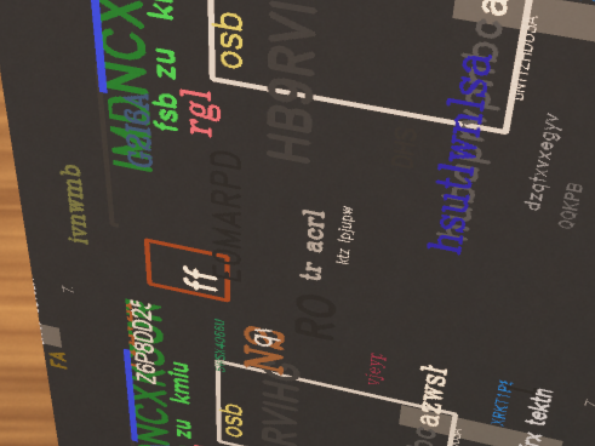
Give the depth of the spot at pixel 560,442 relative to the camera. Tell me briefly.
Seen from the camera, the spot at pixel 560,442 lies at a depth of 0.212 meters.
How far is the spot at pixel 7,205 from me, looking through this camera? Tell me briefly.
Relative to the camera, the spot at pixel 7,205 sits at a depth of 0.355 meters.
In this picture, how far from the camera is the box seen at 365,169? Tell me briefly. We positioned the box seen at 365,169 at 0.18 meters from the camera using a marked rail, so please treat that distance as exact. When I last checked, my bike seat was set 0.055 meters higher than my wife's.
The camera is separated from the box seen at 365,169 by 0.18 meters.
